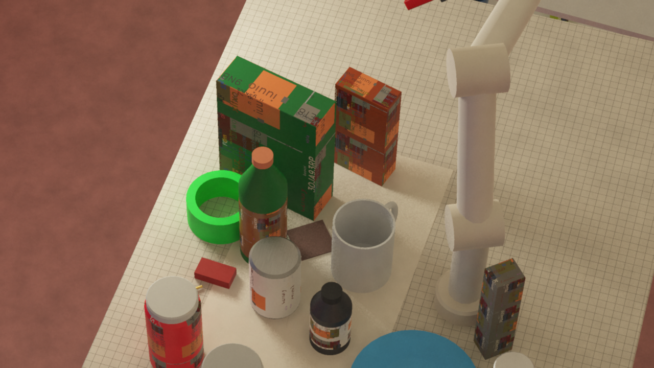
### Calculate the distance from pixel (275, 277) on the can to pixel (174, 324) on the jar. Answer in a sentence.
I get 0.17 m.

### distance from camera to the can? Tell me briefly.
Looks like 2.53 m.

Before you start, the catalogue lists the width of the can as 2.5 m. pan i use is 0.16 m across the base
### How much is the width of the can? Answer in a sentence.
2.5 m can't be right. It looks like about 0.07 m.

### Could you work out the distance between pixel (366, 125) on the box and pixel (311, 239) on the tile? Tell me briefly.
roughly 0.19 m

